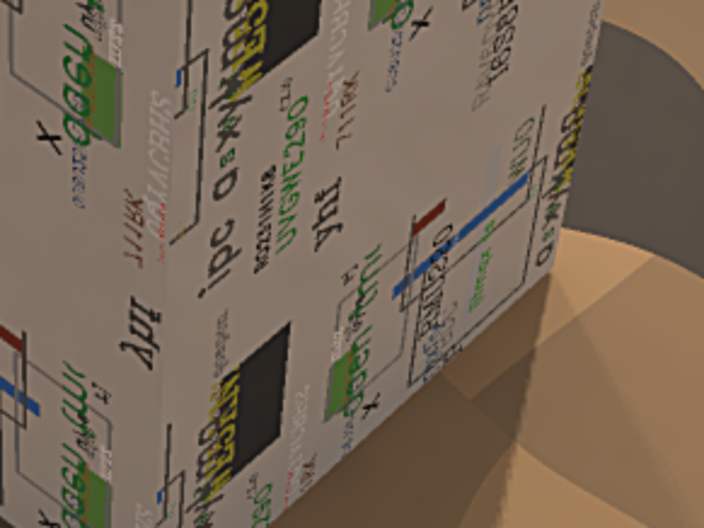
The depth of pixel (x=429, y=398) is 423 millimetres.
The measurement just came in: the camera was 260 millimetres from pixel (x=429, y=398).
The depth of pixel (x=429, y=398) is 260 millimetres.
